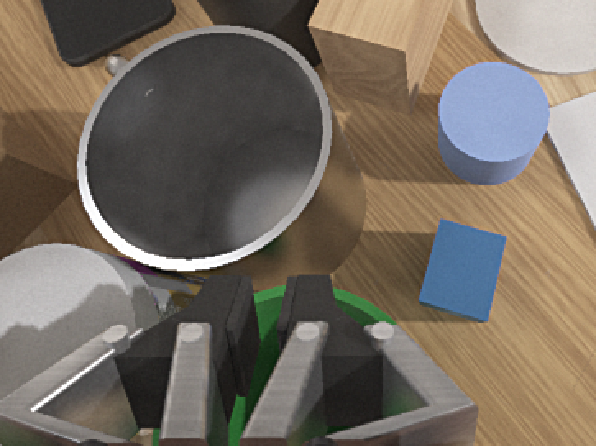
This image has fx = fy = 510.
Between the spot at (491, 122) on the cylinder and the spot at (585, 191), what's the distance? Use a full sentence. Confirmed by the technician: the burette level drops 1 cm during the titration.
The 3D distance between the spot at (491, 122) on the cylinder and the spot at (585, 191) comes to 6.6 cm.

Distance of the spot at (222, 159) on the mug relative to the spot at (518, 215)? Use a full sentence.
The spot at (222, 159) on the mug and the spot at (518, 215) are 16.1 cm apart.

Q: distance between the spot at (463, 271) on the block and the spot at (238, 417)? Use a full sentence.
Going straight from the spot at (463, 271) on the block to the spot at (238, 417) covers 10.4 cm.

